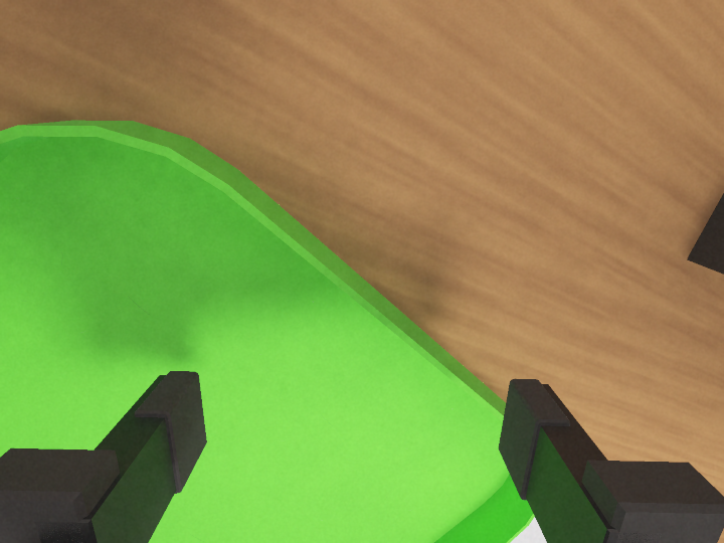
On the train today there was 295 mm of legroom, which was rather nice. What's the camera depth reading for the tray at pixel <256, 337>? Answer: The depth at the tray at pixel <256, 337> is 139 mm.
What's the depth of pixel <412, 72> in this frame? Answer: Relative to the camera, pixel <412, 72> sits at a depth of 117 mm.
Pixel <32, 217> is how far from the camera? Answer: The z-distance from the camera to pixel <32, 217> is 109 mm.
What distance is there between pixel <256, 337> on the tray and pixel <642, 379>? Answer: As the crow flies, pixel <256, 337> on the tray to pixel <642, 379> is 194 mm.
